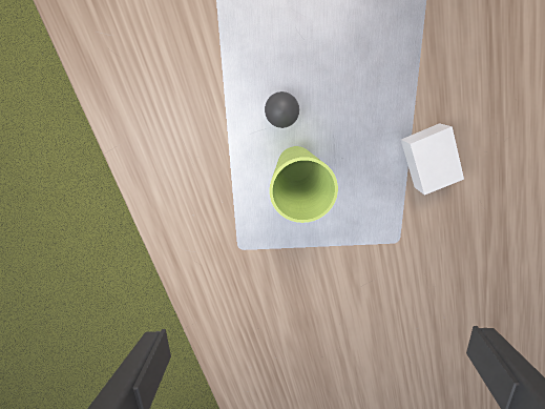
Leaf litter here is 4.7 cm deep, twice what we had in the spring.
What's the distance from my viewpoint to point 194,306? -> Depth: 49.2 cm.
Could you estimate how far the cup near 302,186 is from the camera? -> It's 40 cm away.
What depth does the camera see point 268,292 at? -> I'd estimate 48.5 cm.
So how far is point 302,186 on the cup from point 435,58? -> Just about 21.4 cm.
